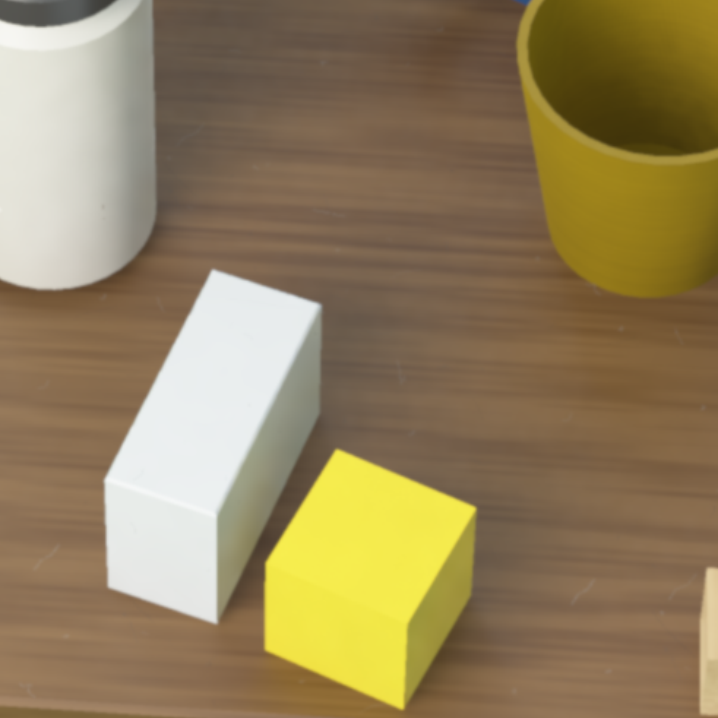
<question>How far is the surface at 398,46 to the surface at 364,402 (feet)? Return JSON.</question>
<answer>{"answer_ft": 0.5}</answer>
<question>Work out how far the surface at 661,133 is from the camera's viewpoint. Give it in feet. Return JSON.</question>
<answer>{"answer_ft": 5.4}</answer>
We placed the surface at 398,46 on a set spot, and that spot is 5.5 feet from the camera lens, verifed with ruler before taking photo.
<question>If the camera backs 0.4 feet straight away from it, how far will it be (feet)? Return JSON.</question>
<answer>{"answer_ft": 5.9}</answer>
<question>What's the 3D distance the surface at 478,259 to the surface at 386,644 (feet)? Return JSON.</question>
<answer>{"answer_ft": 0.5}</answer>
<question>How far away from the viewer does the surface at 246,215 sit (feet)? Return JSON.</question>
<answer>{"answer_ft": 5.4}</answer>
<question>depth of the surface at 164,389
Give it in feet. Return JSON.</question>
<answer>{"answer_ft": 5}</answer>
